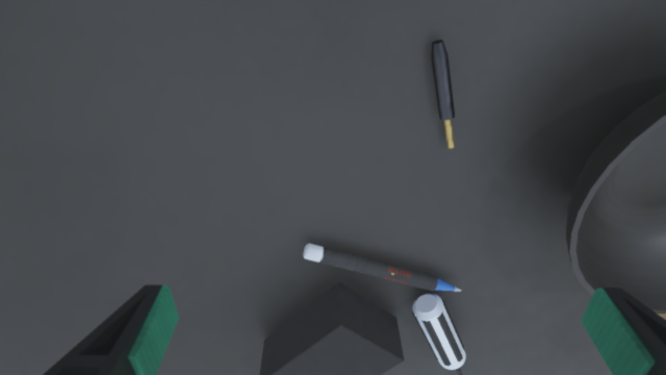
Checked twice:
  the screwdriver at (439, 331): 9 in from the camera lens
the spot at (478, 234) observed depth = 8 in.
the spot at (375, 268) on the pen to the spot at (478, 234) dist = 2 in.
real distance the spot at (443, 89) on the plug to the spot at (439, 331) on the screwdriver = 5 in.
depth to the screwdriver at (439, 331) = 9 in.
